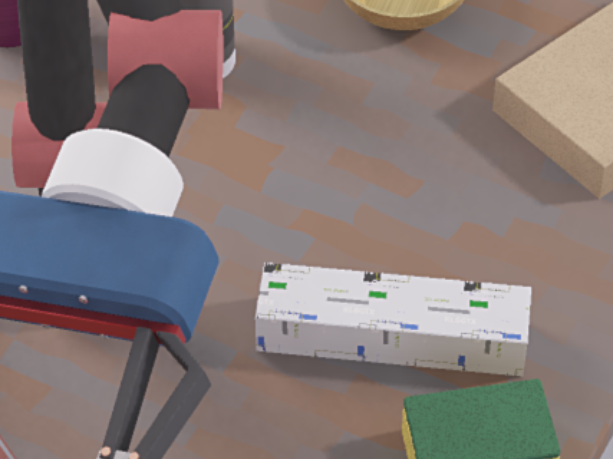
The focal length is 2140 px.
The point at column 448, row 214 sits 1490 millimeters from the camera.
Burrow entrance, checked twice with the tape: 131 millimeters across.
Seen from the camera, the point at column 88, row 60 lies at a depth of 1297 millimeters.
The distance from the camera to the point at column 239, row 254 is 1469 millimeters.
